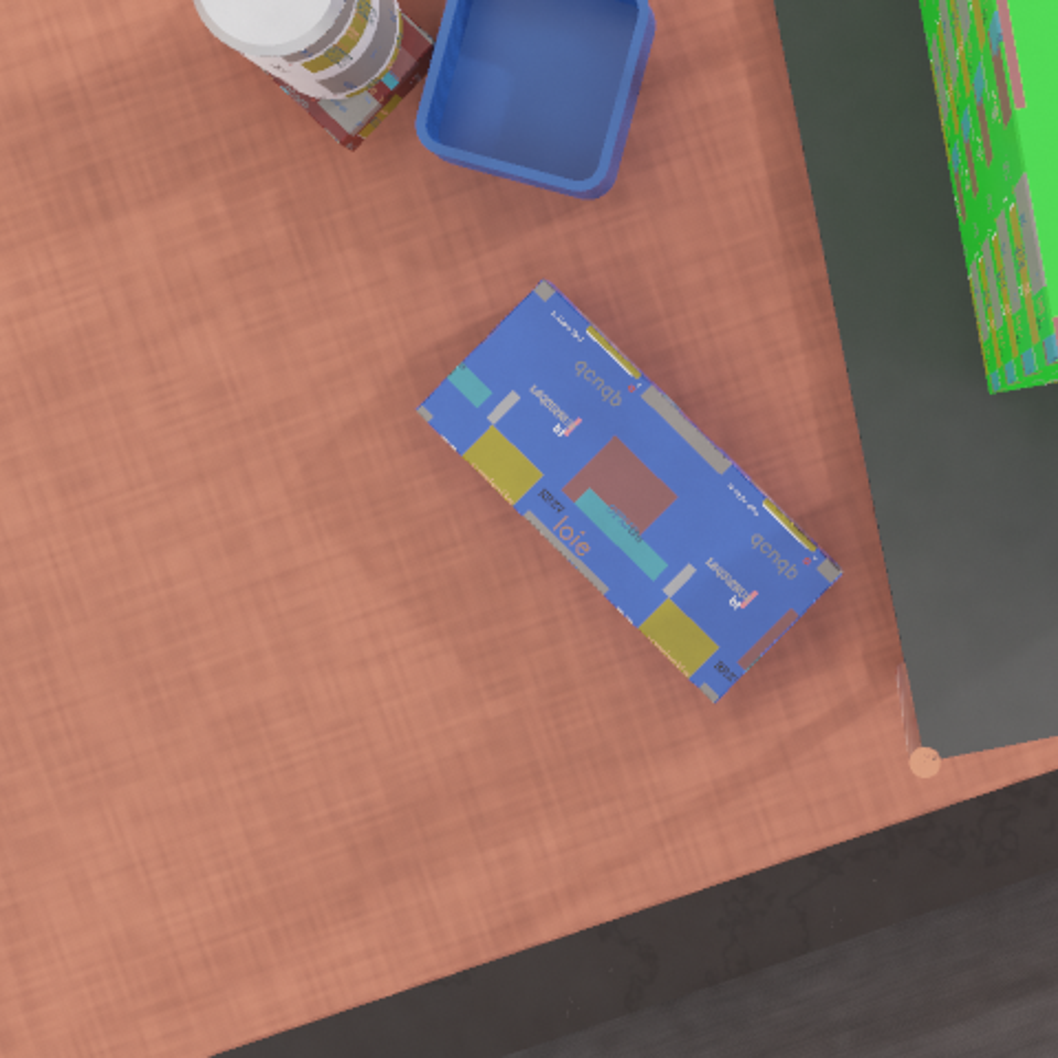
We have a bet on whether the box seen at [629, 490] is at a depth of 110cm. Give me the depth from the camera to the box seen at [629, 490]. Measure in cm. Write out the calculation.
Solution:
Physical size ≈ 19.5 cm
Opposite edges: (481, 344), (779, 636)
Size in the image = sqrt((779 - 481)^2 + (636 - 344)^2) = 417 px
Focal length ≈ 2280 px
Distance = focal length * physical size / size in the image = 2280 * 19.5 / 417 = 106.6 cm
